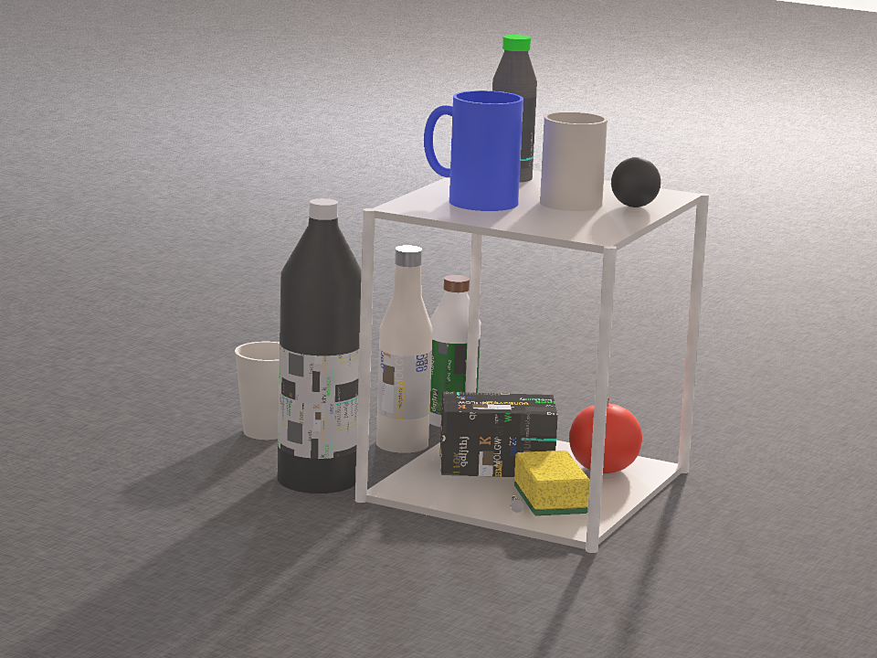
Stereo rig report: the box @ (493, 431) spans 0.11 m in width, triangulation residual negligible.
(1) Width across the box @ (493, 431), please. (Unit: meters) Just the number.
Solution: 0.11
